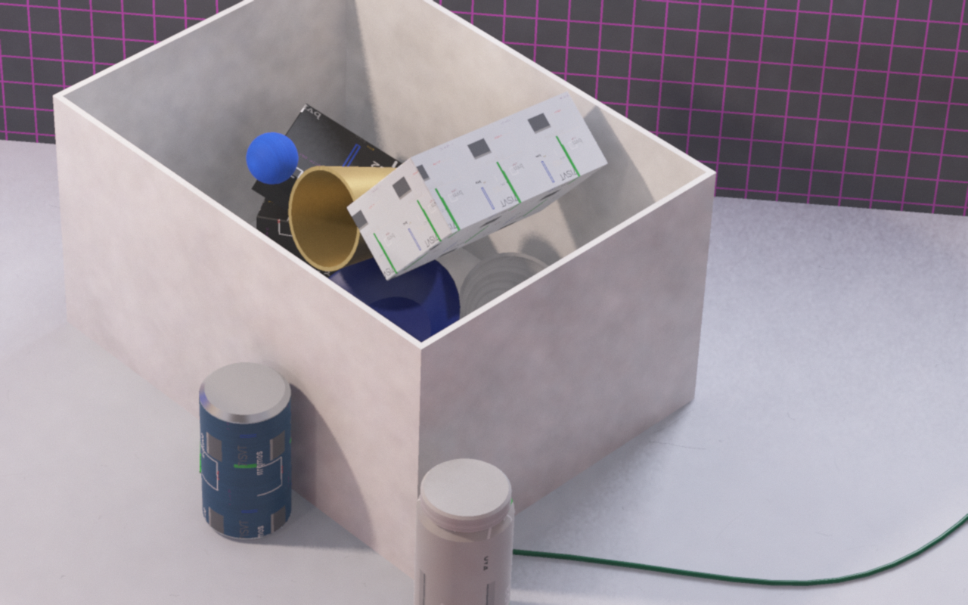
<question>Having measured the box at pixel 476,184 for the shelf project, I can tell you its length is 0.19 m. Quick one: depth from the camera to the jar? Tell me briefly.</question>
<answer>It's 2.26 m away.</answer>
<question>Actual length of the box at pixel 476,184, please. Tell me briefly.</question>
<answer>It's 0.19 m long.</answer>
